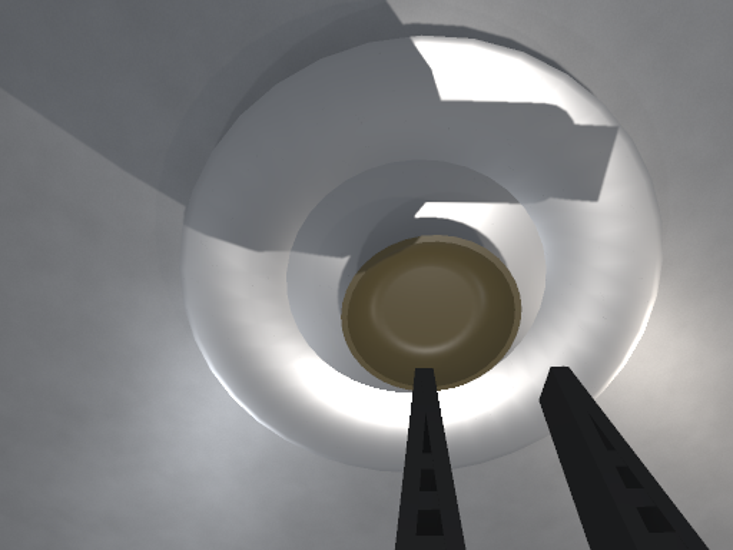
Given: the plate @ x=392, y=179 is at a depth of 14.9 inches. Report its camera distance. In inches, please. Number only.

14.9

